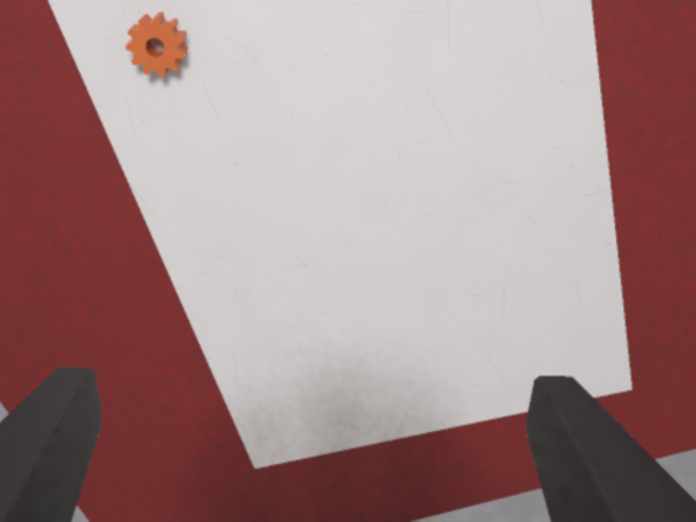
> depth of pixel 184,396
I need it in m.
0.488m
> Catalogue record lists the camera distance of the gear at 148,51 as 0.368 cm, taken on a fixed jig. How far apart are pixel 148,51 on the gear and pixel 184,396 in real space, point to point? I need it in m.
0.227m
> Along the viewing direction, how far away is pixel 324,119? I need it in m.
0.399m
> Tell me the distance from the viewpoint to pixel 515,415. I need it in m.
0.505m
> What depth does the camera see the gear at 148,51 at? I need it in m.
I think there's been a mix-up: it looks like 0.368m, not 0.368 cm.
